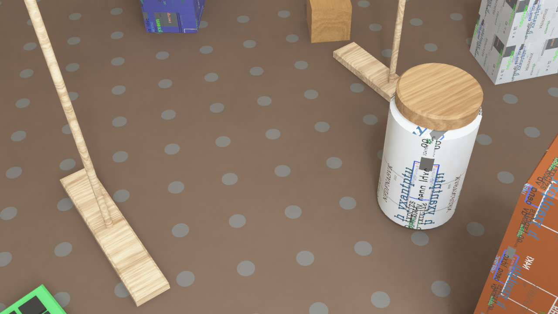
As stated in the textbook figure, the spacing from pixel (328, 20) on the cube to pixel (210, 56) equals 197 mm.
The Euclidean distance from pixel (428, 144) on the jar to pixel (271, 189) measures 240 mm.
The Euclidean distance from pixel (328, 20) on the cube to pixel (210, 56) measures 197 mm.
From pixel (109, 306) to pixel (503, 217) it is 484 mm.
